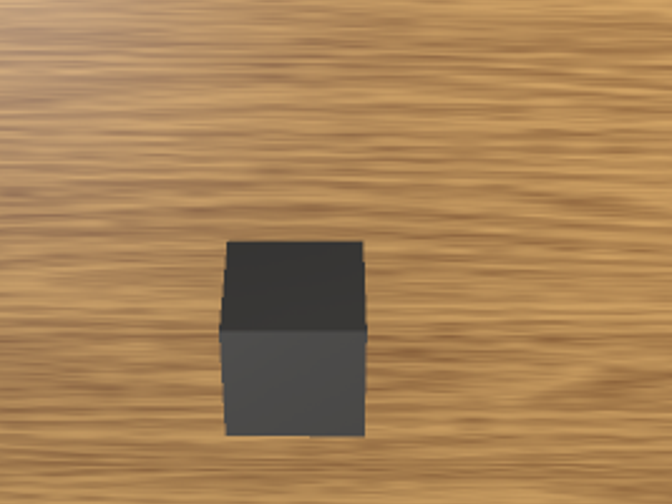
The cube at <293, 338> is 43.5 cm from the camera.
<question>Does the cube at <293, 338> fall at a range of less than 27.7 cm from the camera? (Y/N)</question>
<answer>N</answer>
